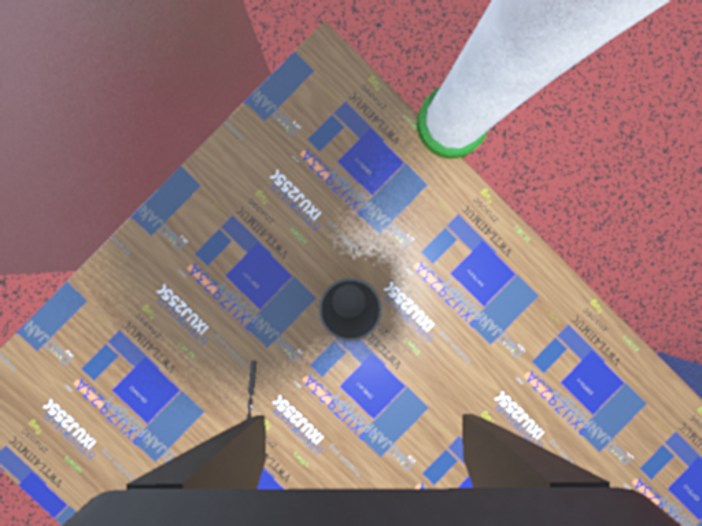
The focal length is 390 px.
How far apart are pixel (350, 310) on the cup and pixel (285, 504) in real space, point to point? Straight line: 17.1 inches.
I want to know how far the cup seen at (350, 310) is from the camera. Maybe 19.9 inches.
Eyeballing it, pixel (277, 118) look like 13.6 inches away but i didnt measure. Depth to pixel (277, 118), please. It's about 19.8 inches away.
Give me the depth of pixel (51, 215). Looks like 30.5 inches.
